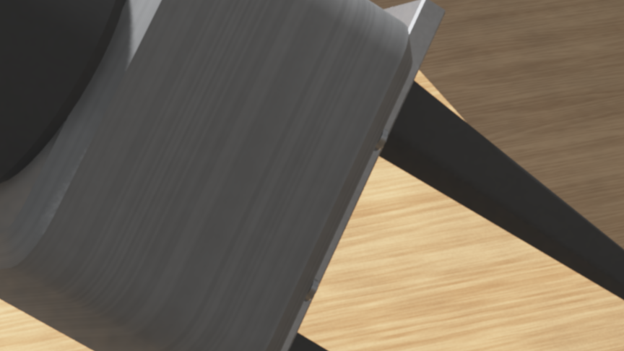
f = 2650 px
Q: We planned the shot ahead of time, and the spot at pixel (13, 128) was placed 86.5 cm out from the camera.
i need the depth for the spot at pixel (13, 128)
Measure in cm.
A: 86.5 cm.
